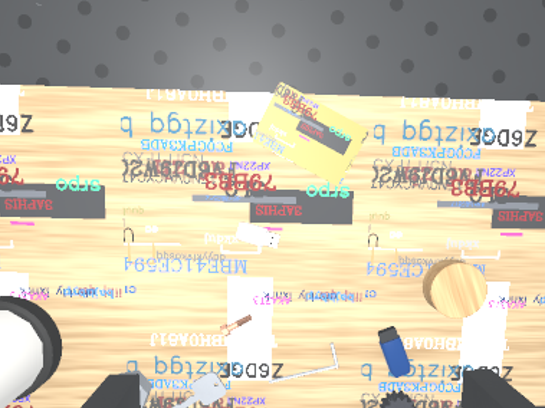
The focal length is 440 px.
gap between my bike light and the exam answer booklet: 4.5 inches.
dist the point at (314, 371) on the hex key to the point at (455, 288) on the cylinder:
5.7 inches
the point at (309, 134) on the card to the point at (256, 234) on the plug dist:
3.8 inches
